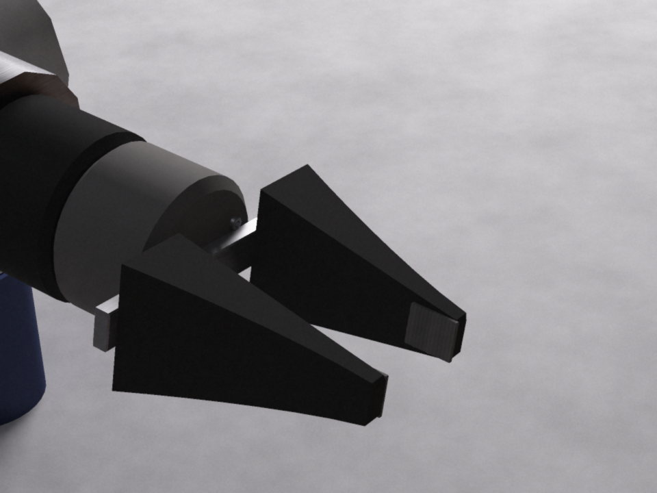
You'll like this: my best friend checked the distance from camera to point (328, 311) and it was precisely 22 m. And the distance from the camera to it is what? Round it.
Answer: Roughly 22 inches. The 22 m figure must have the wrong number or unit.
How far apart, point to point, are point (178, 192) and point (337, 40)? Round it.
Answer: 29 inches.
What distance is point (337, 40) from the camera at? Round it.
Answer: 49 inches.
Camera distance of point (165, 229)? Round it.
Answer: 21 inches.
